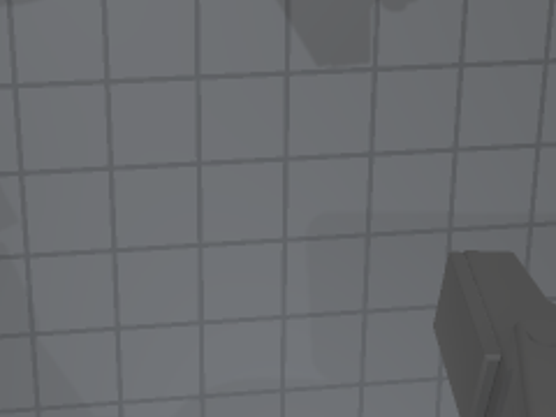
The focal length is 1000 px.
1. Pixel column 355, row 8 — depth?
around 18 cm
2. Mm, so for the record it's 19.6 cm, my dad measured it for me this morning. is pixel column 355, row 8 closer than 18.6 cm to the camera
nope
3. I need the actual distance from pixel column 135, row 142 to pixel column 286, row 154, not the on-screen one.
around 3.1 cm
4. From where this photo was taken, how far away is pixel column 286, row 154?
around 20.4 cm
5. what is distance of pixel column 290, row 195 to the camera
around 20.7 cm
